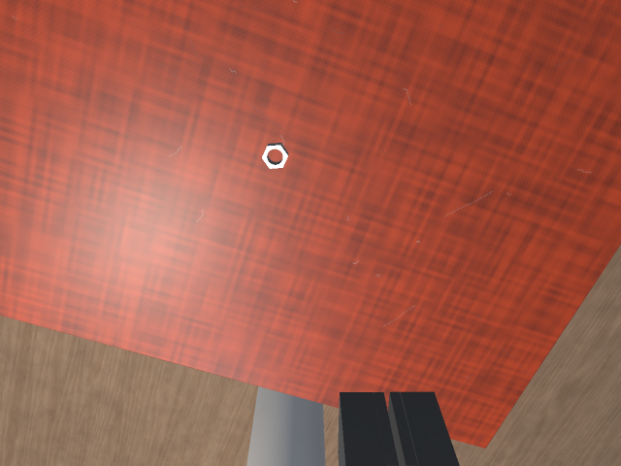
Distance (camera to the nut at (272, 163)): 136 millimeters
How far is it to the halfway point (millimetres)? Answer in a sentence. Going by the figure you gave, it's 68 mm.
